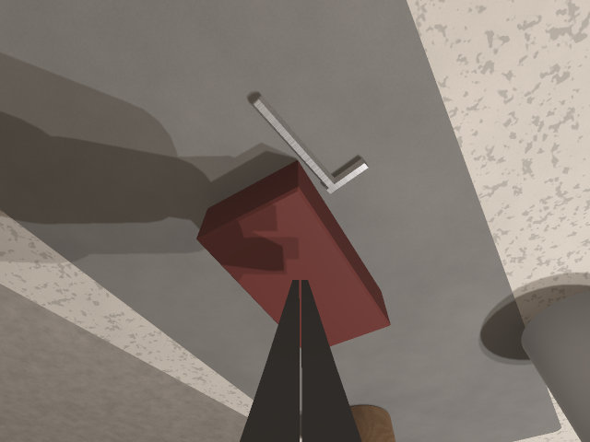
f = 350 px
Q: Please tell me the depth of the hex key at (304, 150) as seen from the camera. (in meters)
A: 0.153 m.
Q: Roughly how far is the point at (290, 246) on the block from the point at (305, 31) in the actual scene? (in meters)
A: 0.087 m.
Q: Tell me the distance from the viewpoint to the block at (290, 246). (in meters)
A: 0.155 m.
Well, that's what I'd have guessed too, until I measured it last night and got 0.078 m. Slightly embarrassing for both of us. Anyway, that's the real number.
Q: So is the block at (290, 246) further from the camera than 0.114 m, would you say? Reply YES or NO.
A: NO.
